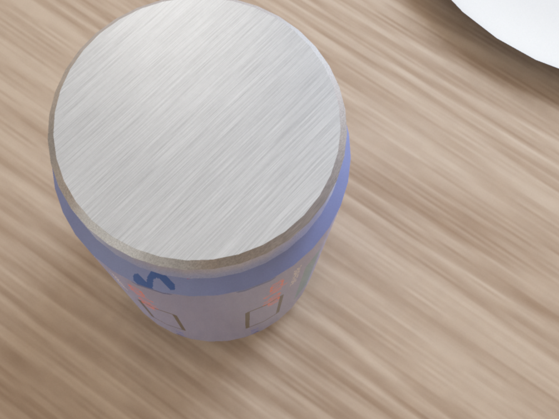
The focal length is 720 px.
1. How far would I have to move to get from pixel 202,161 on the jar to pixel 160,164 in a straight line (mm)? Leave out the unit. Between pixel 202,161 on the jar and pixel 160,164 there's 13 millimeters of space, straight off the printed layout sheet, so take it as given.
13
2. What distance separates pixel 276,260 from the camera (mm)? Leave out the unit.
239
